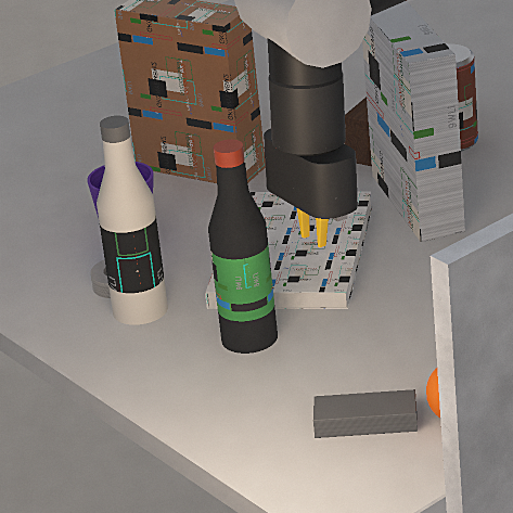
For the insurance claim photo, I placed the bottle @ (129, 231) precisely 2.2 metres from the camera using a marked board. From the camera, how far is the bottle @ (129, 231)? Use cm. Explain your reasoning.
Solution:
Distance from the camera = 220.0 cm (given)
There's nothing to calculate: the depth is 220.0 cm.
